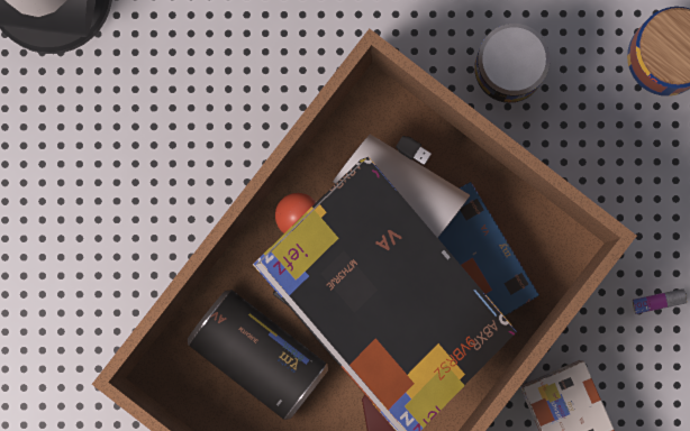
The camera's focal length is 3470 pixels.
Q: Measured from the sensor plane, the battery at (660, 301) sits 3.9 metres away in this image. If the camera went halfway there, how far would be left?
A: Going by the figure you gave, it's 1.95 metres.
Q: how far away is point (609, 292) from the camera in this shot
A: 3.92 metres from the camera.
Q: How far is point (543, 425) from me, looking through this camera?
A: Depth: 3.82 metres.
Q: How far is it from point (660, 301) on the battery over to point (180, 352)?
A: 0.54 metres
